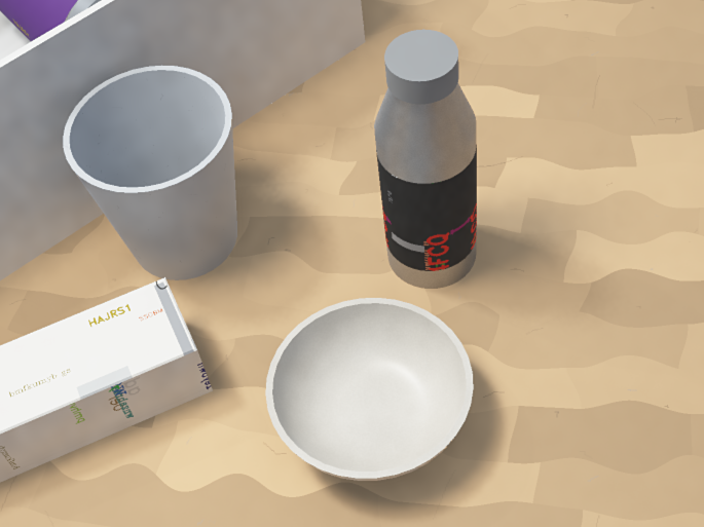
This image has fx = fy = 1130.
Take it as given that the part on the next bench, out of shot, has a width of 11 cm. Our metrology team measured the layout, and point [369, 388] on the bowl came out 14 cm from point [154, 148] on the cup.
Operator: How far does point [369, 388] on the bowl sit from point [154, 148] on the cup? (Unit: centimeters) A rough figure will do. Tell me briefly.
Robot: 14 cm
